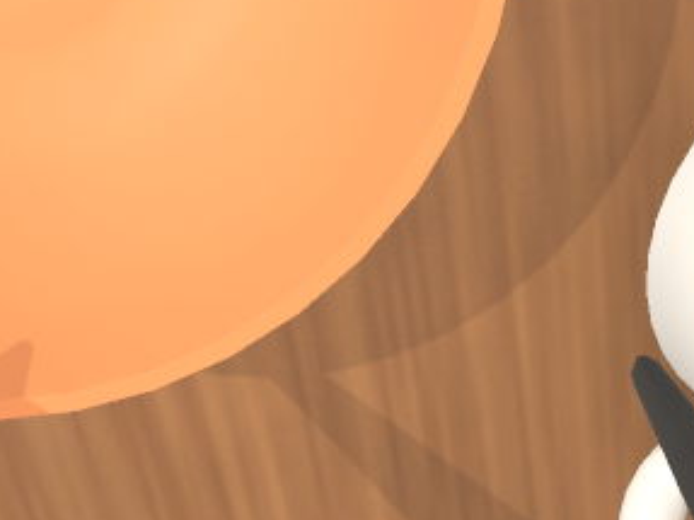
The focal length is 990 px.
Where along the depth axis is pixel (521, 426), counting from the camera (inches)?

8.4 inches

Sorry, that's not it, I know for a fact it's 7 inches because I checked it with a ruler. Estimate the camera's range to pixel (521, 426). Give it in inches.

7 inches

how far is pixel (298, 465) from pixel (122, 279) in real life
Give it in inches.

2.5 inches

